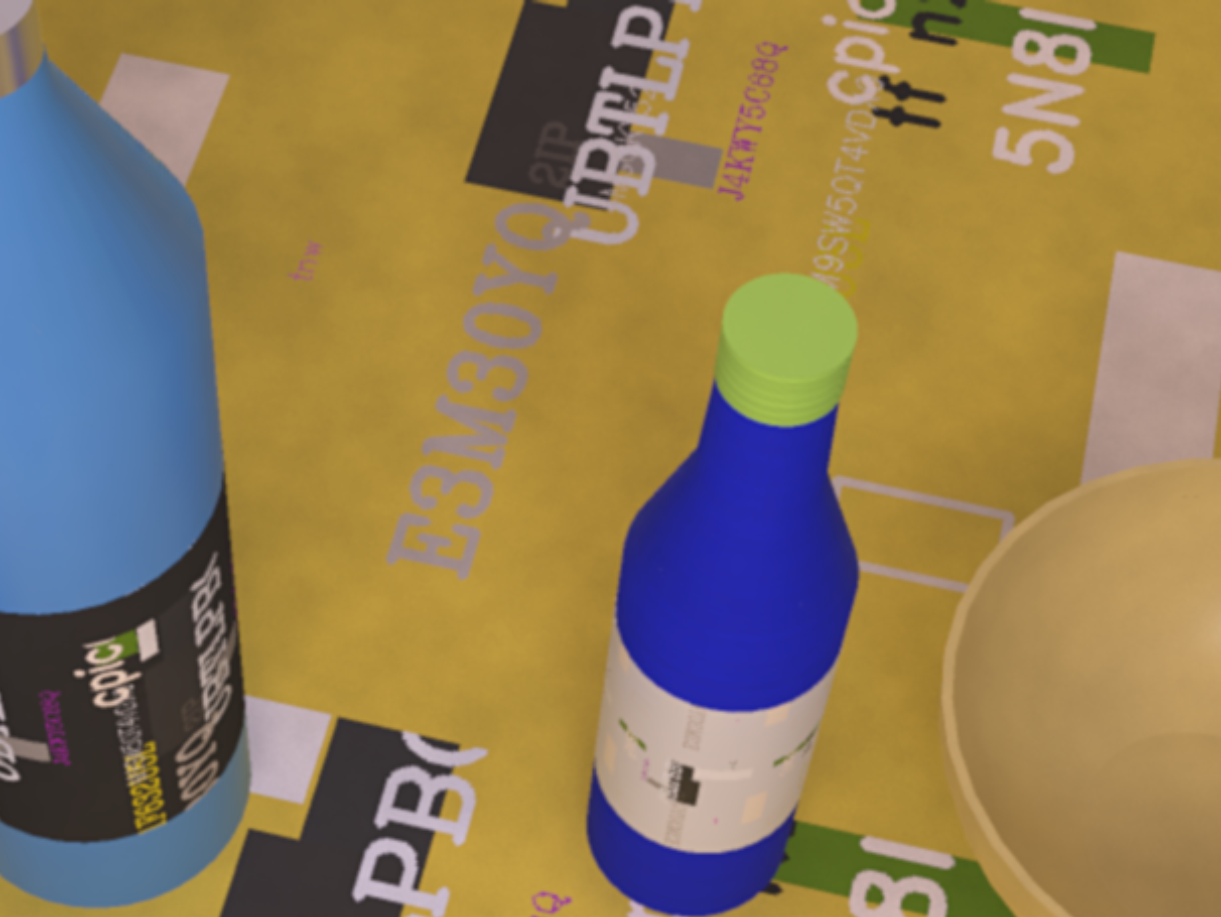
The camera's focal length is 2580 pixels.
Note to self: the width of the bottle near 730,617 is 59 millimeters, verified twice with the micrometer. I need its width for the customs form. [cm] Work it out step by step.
Real size ≈ 5.9 cm (given)
Answer: 5.9 cm
